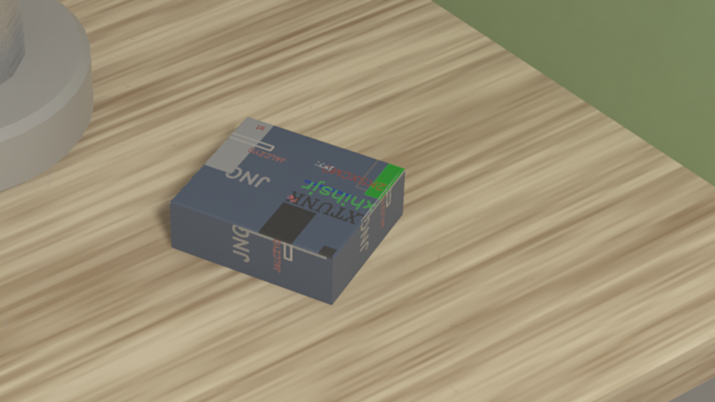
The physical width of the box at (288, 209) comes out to 9 cm.
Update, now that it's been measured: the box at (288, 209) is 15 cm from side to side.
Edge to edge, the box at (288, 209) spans 15 cm.
